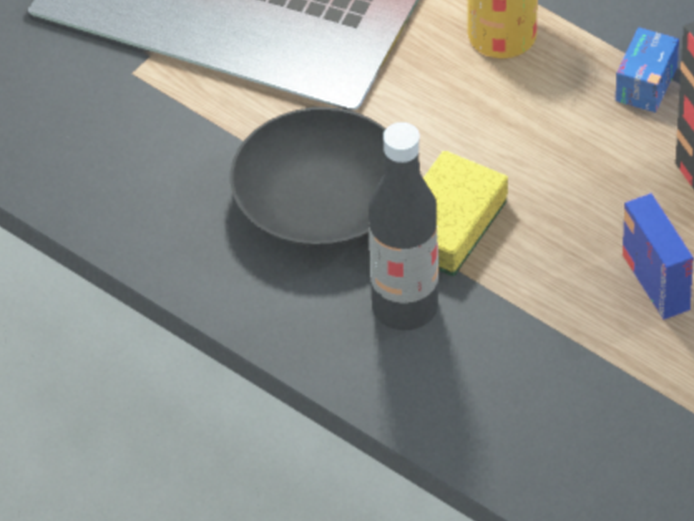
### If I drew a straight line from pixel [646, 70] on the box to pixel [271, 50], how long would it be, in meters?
~0.36m

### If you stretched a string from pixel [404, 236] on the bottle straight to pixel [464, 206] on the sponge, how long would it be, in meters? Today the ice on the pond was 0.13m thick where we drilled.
~0.16m

